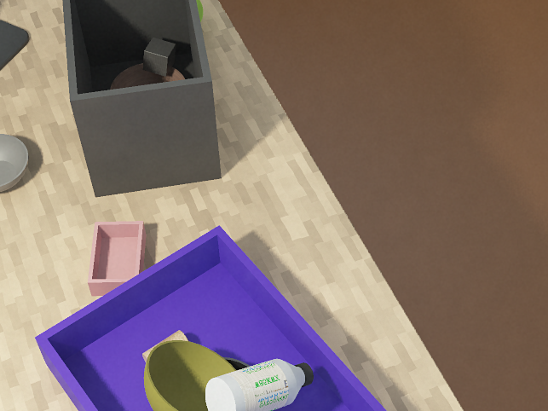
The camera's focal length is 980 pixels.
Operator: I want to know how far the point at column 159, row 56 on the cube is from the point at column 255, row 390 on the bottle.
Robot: Approx. 26.1 inches.
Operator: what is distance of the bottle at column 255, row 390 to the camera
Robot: Approx. 47.4 inches.
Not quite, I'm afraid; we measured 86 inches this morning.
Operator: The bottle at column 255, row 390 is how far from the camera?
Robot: 86 inches.
